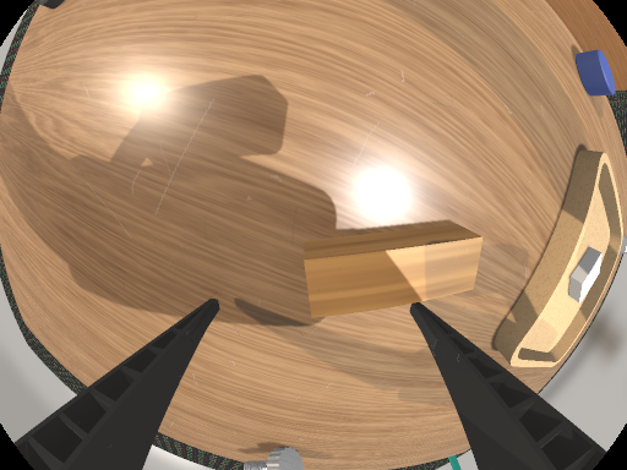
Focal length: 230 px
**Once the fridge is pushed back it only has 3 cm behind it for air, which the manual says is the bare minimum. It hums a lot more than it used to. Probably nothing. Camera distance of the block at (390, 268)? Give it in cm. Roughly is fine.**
8

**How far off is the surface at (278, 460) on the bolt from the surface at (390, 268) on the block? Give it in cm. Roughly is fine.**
22

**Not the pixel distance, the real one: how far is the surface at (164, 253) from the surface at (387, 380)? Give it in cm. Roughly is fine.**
15

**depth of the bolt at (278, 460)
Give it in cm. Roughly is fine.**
14

